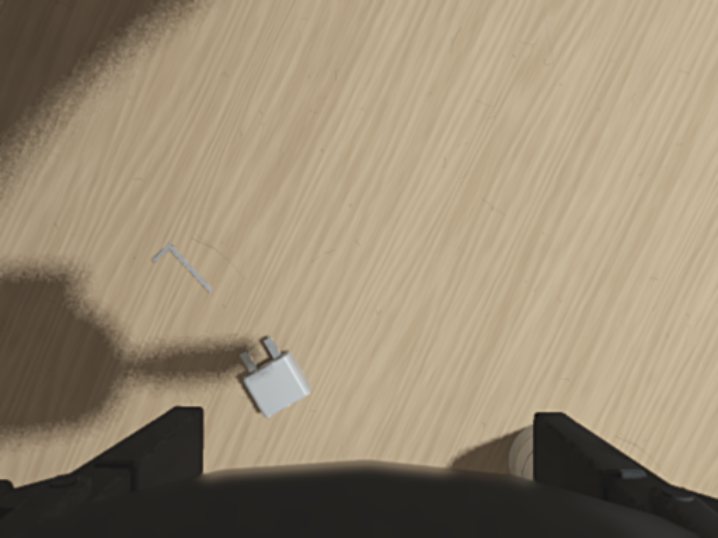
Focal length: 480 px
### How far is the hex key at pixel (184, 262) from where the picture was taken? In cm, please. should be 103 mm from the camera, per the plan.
38.3 centimetres.

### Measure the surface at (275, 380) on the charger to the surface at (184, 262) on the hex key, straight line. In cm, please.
11.9 centimetres.

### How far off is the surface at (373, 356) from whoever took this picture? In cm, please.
39 centimetres.

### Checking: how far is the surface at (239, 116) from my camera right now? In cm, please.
38.2 centimetres.

